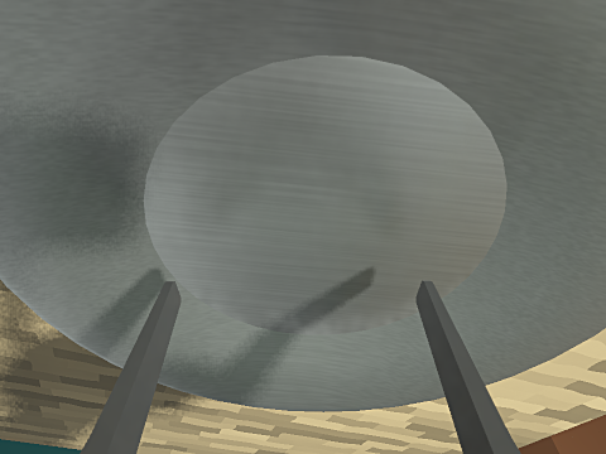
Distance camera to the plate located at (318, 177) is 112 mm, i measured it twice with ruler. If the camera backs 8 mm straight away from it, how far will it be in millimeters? 120
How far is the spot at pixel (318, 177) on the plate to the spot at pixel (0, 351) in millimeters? 222
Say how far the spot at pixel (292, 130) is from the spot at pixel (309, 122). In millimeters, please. 6
